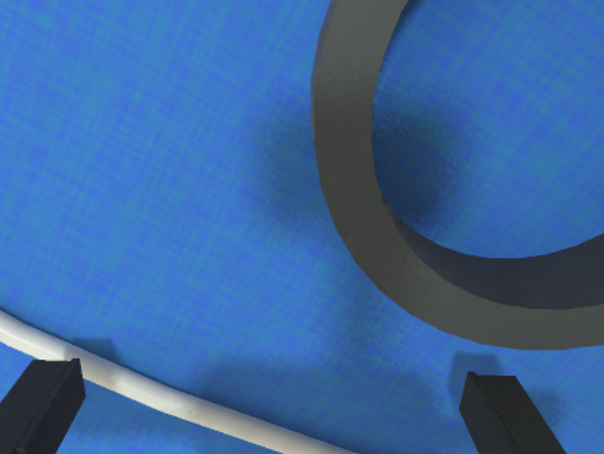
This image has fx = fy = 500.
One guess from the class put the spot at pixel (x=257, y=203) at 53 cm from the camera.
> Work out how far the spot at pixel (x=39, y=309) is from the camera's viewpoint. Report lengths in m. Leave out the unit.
0.13
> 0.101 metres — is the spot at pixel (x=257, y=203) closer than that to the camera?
no
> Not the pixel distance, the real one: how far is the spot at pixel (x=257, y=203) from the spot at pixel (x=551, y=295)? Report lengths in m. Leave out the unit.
0.067
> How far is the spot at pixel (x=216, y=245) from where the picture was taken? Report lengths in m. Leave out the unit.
0.123
